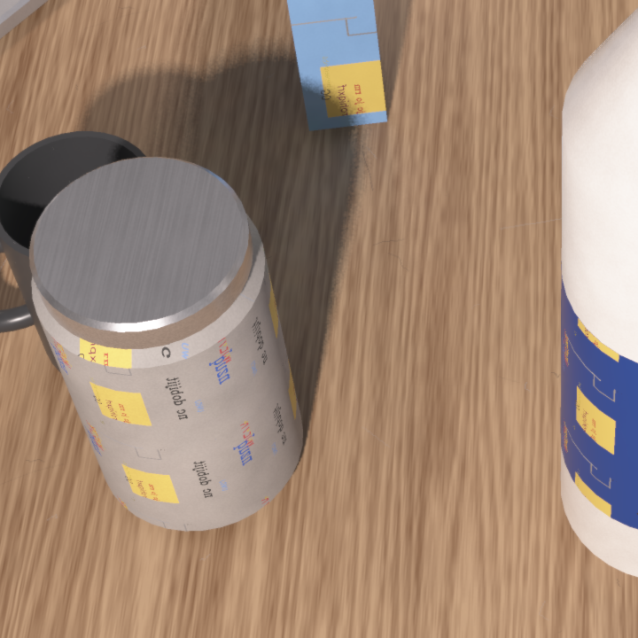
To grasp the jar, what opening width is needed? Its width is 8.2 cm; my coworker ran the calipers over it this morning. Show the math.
True size = 8.2 cm (your figure)
Answer: 8.2 cm
